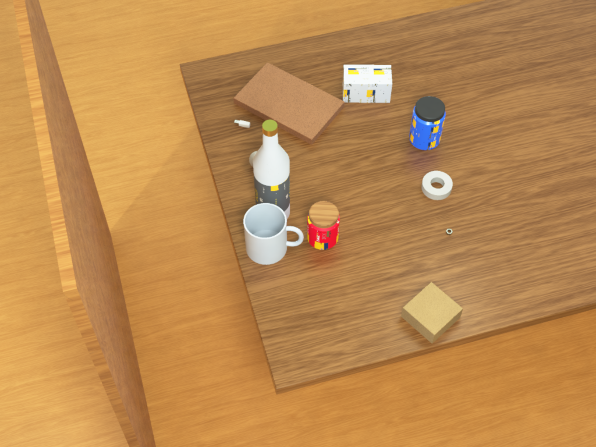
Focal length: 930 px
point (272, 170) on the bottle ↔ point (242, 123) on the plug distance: 1 foot
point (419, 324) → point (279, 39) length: 6 feet
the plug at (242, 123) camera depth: 7 feet
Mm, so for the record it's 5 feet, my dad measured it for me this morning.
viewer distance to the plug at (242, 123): 5 feet
